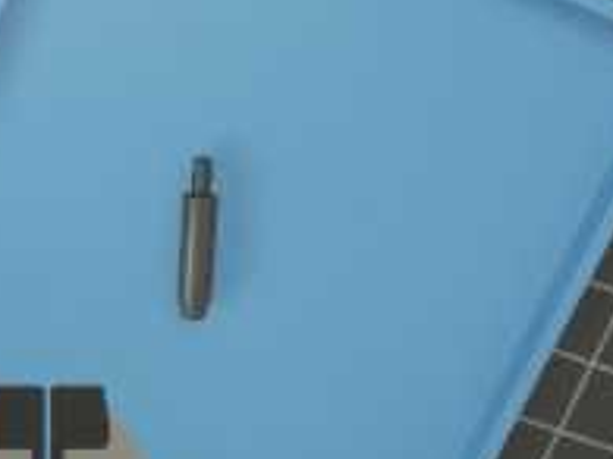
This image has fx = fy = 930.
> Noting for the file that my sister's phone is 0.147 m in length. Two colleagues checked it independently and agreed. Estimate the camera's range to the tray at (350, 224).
0.292 m.
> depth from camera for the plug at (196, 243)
0.268 m.
